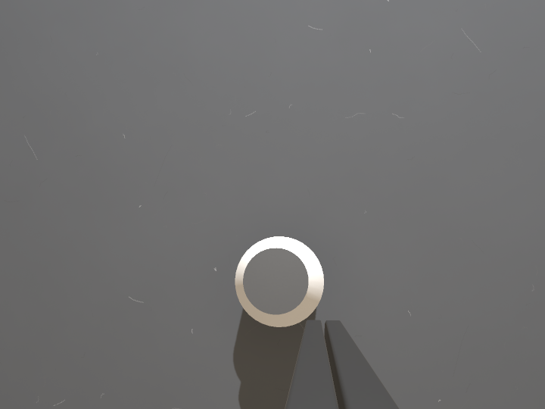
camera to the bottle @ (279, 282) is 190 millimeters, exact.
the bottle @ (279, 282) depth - 190 millimeters
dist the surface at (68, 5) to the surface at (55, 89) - 72 millimeters
